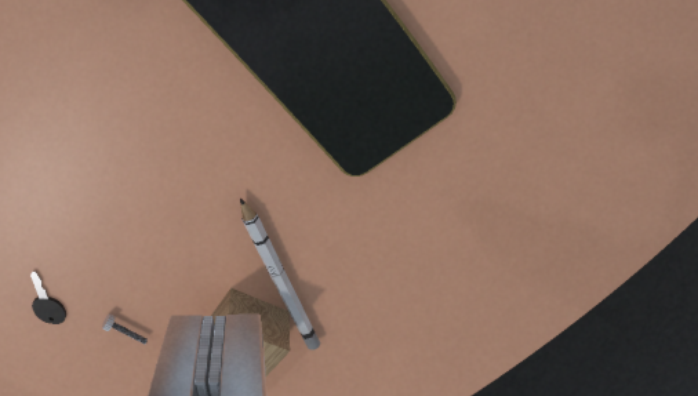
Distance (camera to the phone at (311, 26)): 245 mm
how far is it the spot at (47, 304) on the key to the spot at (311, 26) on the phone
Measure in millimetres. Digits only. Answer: 260
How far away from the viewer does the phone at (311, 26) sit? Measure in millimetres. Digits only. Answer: 245
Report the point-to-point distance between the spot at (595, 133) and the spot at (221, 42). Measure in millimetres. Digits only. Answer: 221
